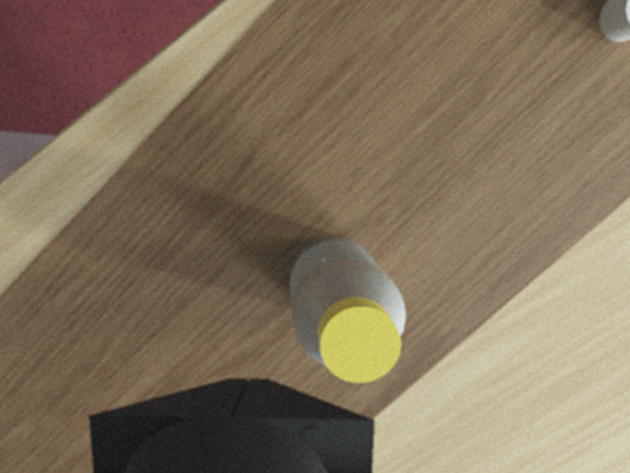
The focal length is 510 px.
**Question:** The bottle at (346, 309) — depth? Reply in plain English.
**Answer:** The range from the camera to the bottle at (346, 309) is 18.8 centimeters.

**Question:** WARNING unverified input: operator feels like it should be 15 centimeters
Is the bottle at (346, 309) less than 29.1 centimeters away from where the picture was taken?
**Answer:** Yes.

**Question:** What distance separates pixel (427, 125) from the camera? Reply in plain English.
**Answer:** The depth of pixel (427, 125) is 28.4 centimeters.

